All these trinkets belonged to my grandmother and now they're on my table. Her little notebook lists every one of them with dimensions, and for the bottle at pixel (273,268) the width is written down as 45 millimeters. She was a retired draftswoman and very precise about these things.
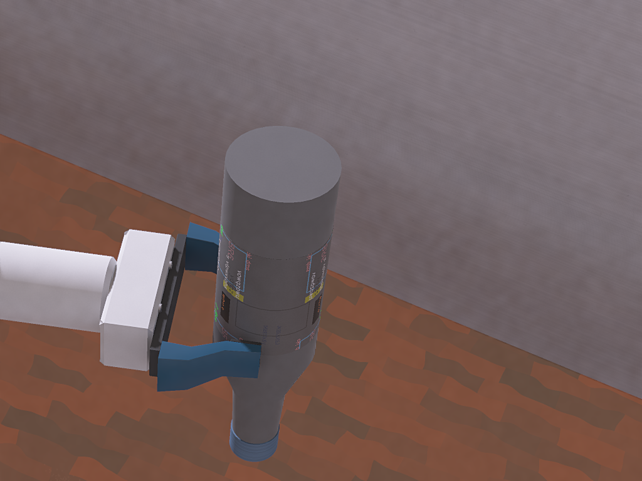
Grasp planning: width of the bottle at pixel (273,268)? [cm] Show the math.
Actual size ~ 4.5 cm (given)
So the width is 4.5 cm.
